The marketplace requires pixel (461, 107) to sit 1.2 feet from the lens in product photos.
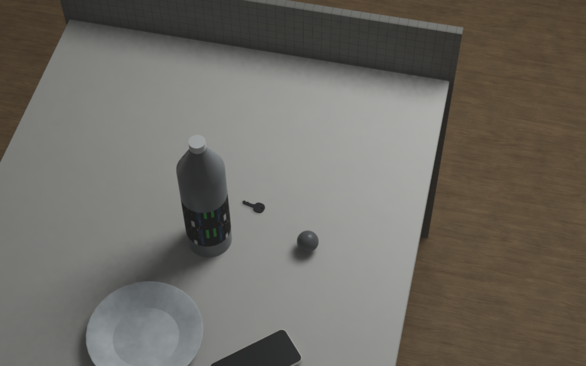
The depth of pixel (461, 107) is 10.3 feet.
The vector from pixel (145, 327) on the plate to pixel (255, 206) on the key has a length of 1.1 feet.
